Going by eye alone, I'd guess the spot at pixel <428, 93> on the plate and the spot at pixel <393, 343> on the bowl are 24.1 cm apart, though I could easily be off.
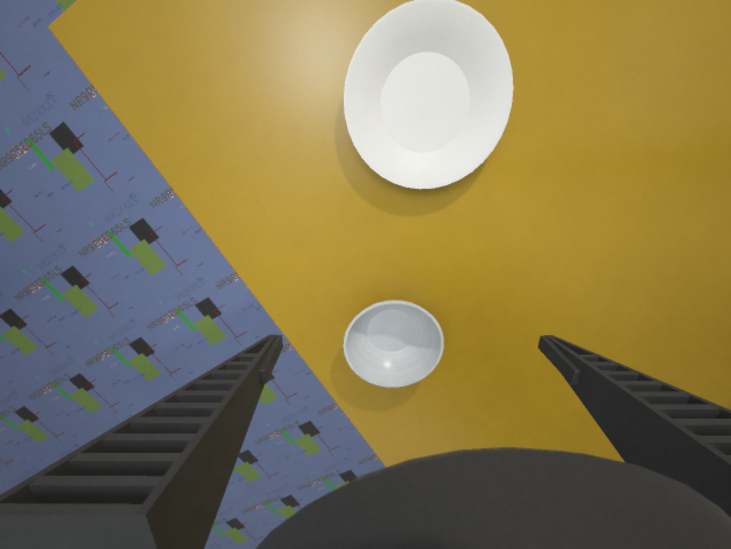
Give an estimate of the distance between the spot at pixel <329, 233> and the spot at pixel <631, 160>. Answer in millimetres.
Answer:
304
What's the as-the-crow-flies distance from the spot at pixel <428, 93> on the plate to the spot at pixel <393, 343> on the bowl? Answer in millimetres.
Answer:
262
